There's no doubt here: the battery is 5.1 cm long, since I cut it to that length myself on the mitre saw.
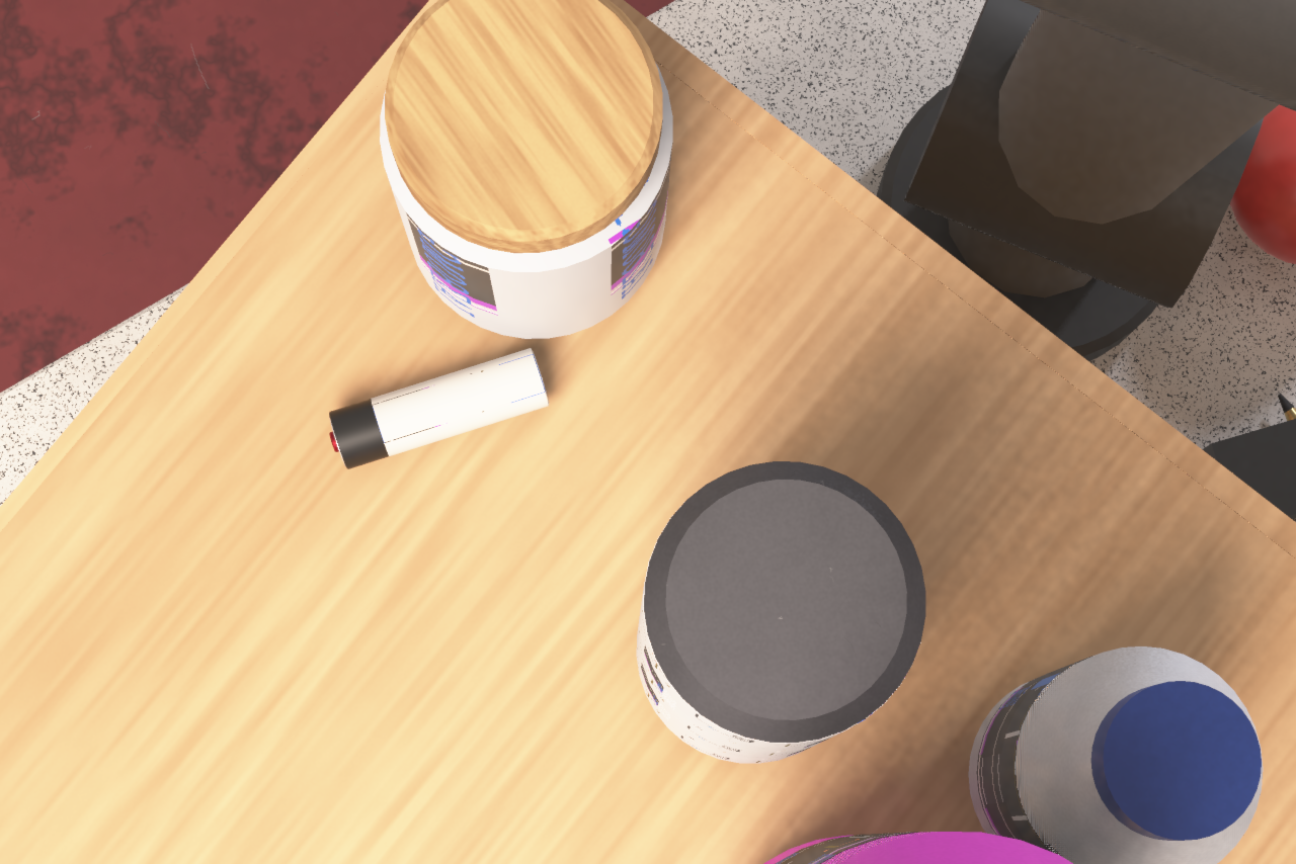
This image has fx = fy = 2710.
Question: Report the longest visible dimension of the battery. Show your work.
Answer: Physical span = 5.1 cm, as given
No estimate is needed, so the answer is 5.1 cm.
